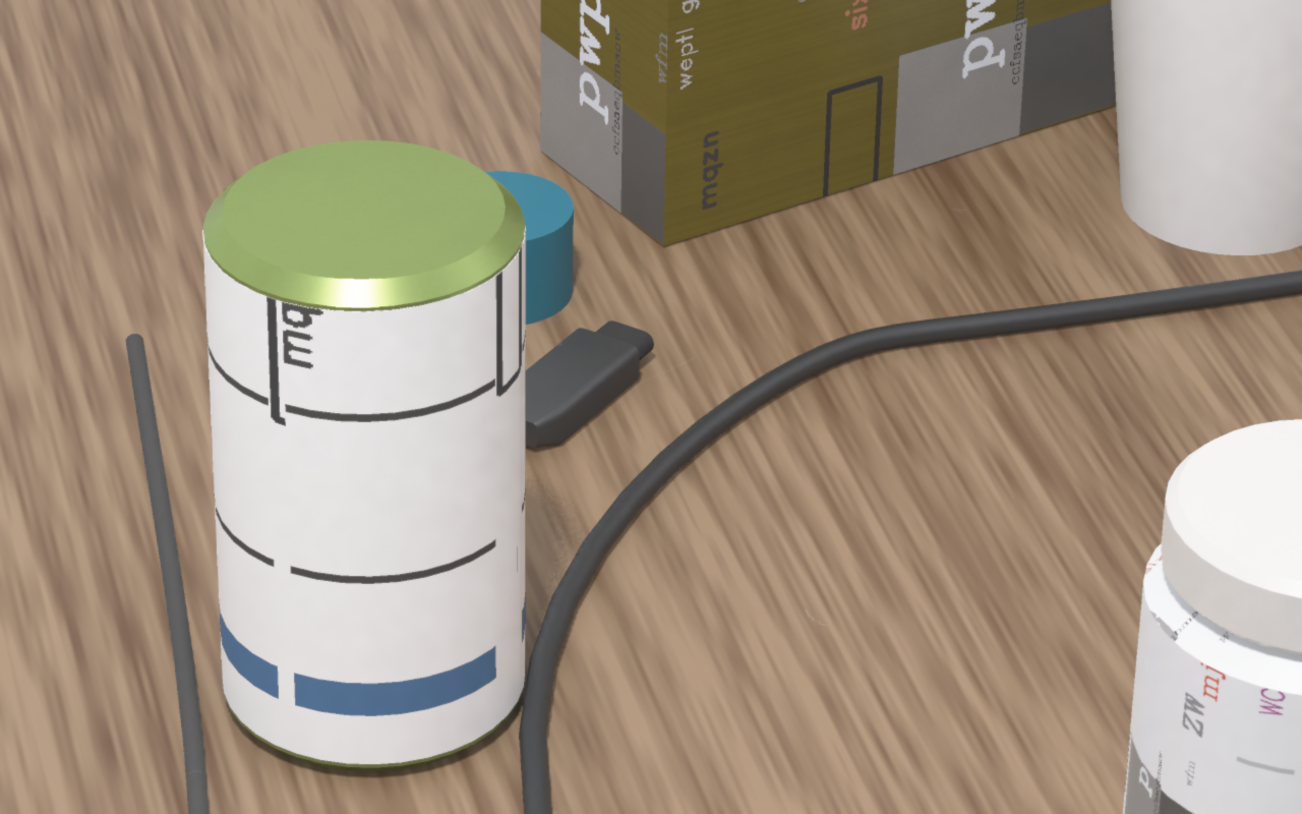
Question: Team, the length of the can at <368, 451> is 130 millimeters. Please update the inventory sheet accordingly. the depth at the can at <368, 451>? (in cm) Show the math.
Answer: Physical span = 13.0 cm (from the question)
Endpoints: (364, 140), (364, 770)
Span in pixels = 770 − 140 = 630 px
Focal length ≈ 4450 px
Depth = focal length × physical span / span in pixels = 4450 × 13.0 / 630 = 91.8 cm
